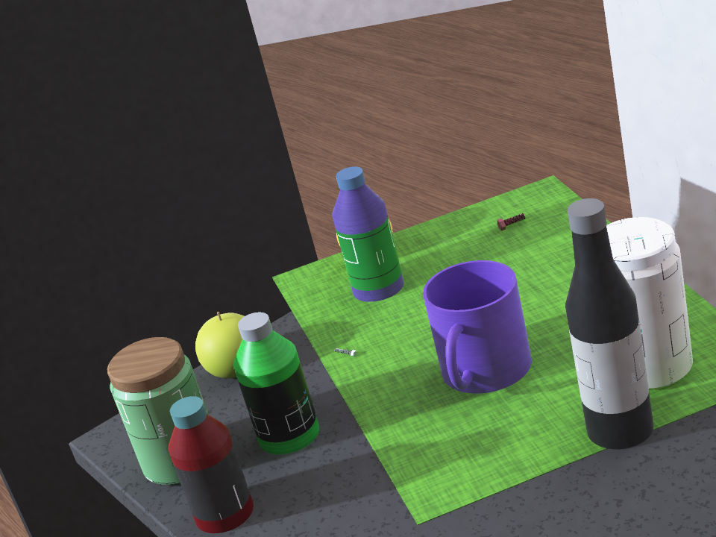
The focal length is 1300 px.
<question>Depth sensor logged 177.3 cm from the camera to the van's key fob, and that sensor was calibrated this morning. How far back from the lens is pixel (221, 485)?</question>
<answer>116 cm</answer>
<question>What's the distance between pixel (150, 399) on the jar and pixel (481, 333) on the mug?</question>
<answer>31.7 cm</answer>
